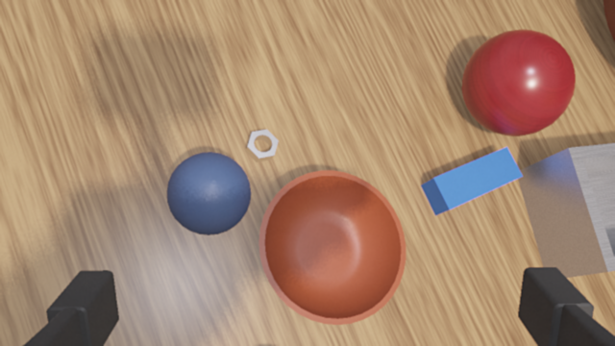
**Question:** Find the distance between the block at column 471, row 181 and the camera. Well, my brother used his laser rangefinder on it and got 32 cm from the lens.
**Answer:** 32 cm

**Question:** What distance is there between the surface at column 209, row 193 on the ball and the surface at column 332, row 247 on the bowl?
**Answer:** 8.4 cm

